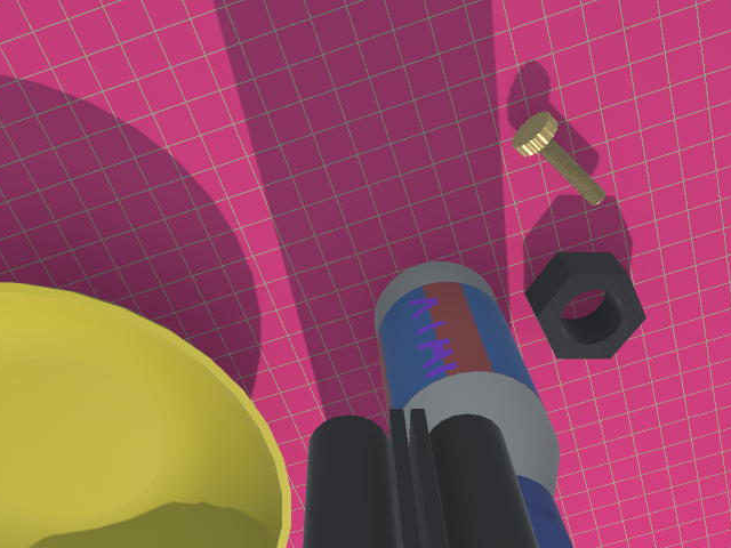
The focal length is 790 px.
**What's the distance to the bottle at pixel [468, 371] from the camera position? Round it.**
About 21 centimeters.

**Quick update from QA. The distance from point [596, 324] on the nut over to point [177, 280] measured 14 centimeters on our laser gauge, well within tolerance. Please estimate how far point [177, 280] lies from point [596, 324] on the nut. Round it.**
14 centimeters.

